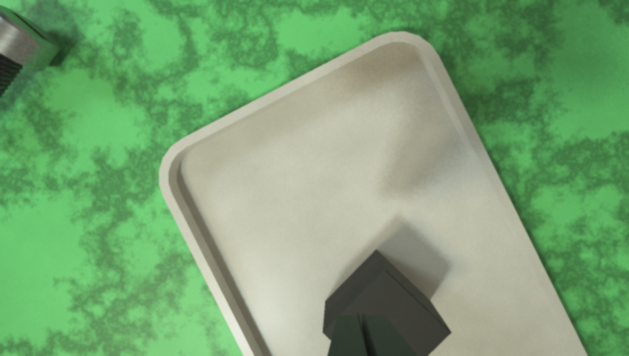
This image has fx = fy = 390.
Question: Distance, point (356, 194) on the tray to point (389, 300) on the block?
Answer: 2.2 inches

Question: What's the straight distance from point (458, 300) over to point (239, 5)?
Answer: 7.3 inches

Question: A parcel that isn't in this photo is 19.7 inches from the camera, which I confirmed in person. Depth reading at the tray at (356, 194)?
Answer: 7.6 inches

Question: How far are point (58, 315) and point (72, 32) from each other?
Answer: 6 inches

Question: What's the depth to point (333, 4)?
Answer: 7.6 inches

